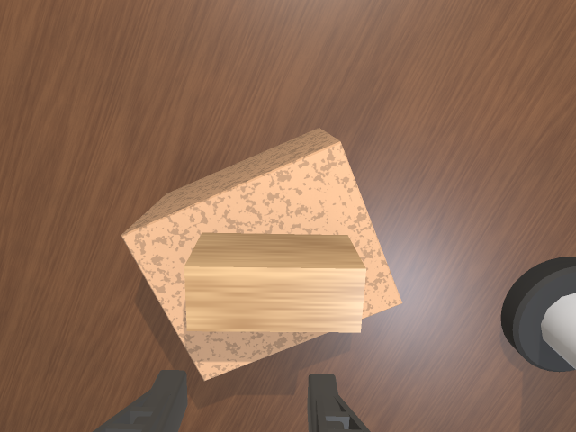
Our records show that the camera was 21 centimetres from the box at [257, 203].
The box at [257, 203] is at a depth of 21 centimetres.
